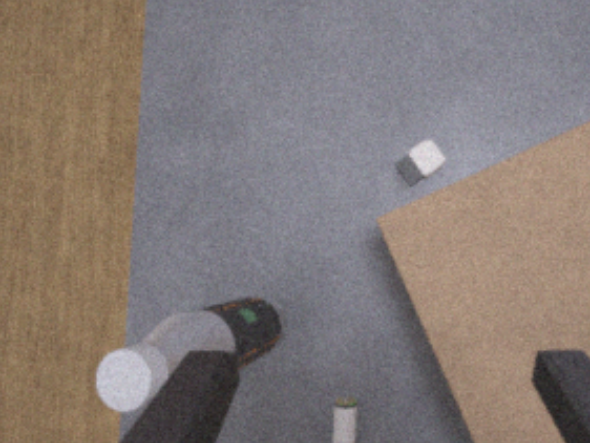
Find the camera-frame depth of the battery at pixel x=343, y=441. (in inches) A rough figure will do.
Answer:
12
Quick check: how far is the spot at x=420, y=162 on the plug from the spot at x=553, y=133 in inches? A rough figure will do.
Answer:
4
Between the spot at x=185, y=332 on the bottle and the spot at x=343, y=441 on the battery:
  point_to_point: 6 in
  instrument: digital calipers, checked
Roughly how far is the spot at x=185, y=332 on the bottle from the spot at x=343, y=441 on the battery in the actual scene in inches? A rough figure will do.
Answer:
6
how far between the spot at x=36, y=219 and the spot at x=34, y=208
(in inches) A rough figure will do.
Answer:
1
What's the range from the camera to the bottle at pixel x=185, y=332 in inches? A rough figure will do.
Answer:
9
